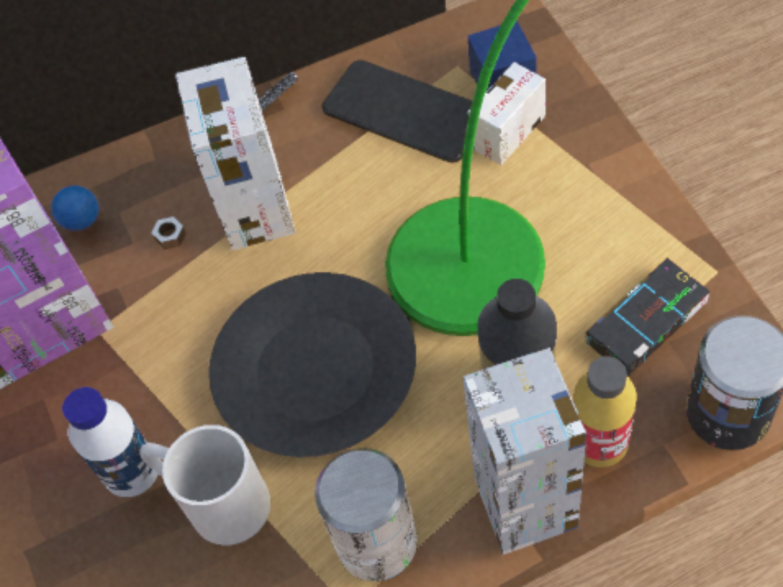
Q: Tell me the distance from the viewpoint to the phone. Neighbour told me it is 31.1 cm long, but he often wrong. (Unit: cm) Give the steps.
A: Real size: about 14.5 cm
Opposite edges: (336, 85), (464, 132)
Size in the image = sqrt((464 - 336)^2 + (132 - 85)^2) = 136 px
Focal length: about 1200 px
Distance = focal length * real size / size in the image = 1200 * 14.5 / 136 = 127.9 cm
